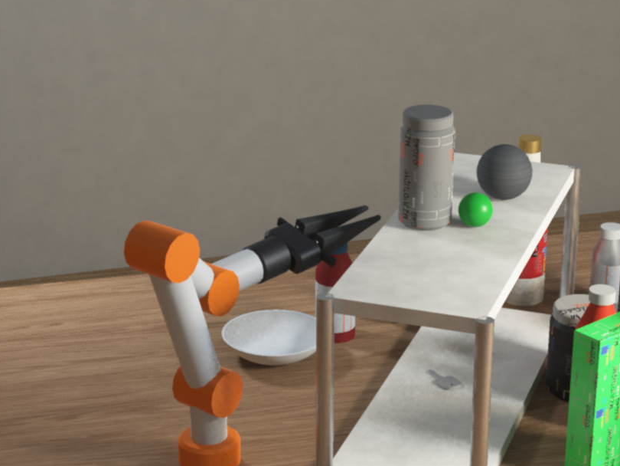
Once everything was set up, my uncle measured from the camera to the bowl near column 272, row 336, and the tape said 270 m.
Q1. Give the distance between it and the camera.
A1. That 270 m doesn't fit this picture. I'd estimate 2.11 m.

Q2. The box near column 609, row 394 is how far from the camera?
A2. 1.76 m.

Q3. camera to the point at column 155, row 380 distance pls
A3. 2.01 m.

